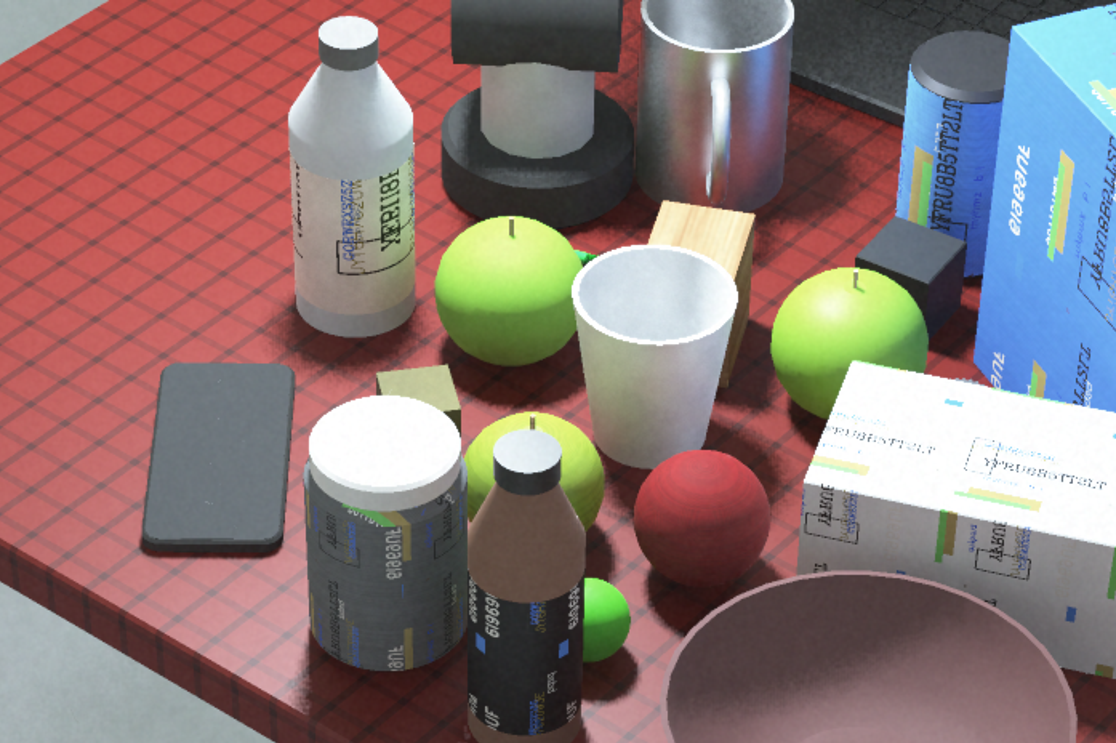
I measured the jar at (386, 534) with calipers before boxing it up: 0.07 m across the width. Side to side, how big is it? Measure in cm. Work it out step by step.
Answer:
Actual size ≈ 7.0 cm, as given
So the width is 7.0 cm.
